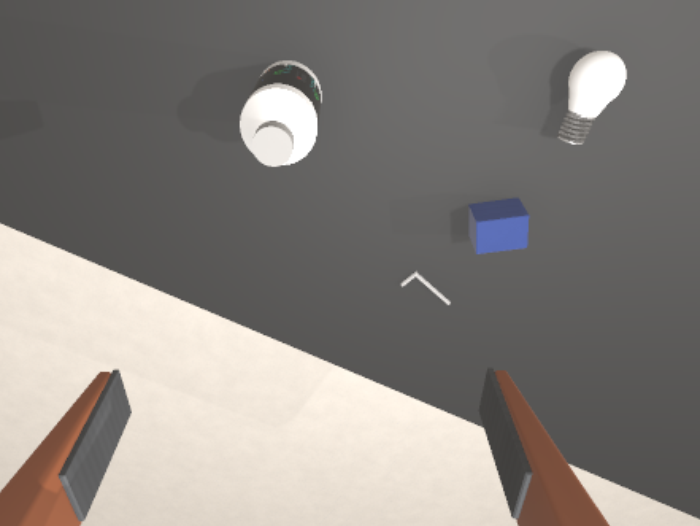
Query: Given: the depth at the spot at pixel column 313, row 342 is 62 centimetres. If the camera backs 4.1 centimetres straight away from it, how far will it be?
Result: 66.1 centimetres.
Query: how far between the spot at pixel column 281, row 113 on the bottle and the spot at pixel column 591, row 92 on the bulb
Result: Around 24.8 centimetres.
